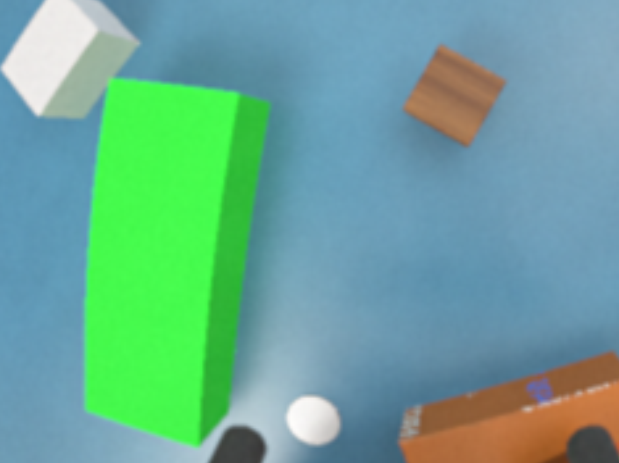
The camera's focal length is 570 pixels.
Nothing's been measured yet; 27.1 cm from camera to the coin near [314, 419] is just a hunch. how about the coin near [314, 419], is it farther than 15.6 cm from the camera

Yes.

